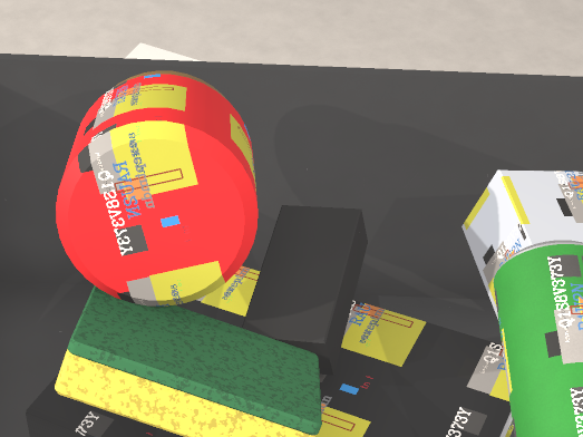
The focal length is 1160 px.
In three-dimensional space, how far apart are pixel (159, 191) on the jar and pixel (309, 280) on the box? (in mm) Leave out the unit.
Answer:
104
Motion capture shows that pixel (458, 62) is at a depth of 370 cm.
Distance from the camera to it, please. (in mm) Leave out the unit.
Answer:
3700
